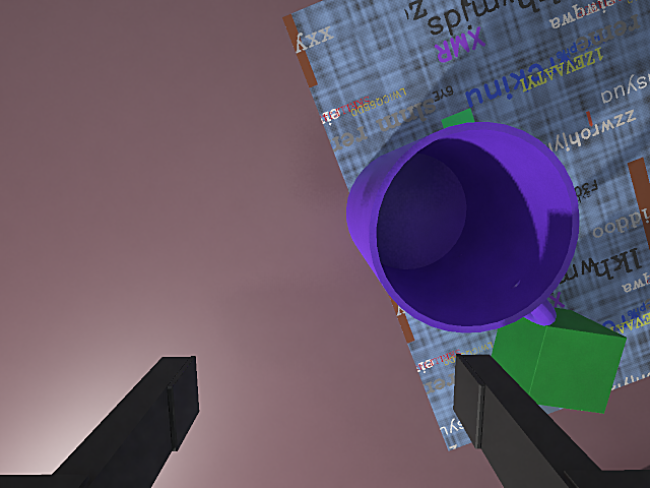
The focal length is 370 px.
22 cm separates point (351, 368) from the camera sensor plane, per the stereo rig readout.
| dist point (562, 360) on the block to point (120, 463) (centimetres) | 19 |
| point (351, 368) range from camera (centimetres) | 22 |
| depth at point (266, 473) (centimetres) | 23 |
